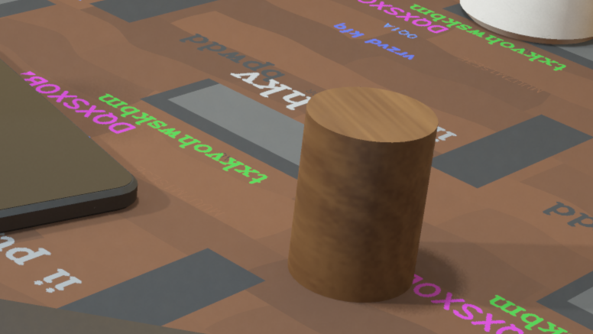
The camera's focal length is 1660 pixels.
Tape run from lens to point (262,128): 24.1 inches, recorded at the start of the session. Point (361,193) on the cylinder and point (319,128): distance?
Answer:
about 0.9 inches
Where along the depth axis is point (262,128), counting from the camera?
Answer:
24.1 inches
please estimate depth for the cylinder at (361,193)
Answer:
about 19.3 inches
